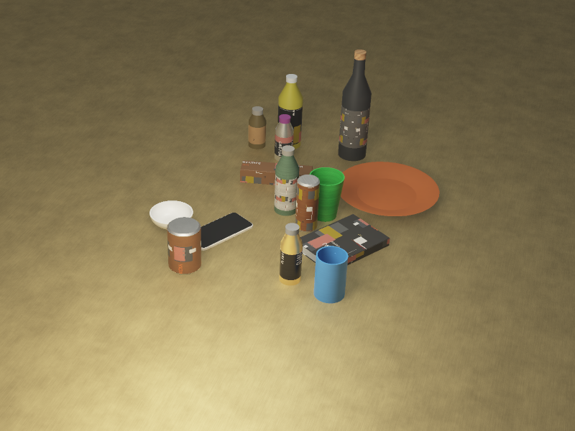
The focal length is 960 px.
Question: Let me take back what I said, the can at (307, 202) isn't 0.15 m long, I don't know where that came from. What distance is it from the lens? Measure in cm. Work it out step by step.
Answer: Real size ≈ 13.9 cm
Edge pixels: (306, 231), (308, 175)
Apparent size = √((308 − 306)² + (231 − 175)²) = 56 px
Distance from the camera = focal length × real size / apparent size = 960 × 13.9 / 56 = 238.3 cm
